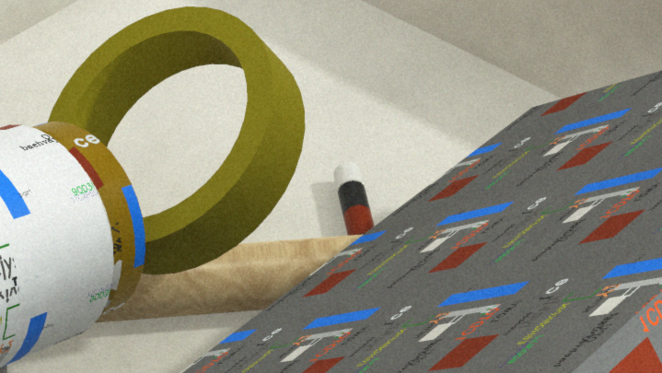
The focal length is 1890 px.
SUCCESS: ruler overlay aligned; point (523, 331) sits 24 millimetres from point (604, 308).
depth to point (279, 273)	679 millimetres.
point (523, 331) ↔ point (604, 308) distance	24 millimetres.
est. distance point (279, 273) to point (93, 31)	202 millimetres.
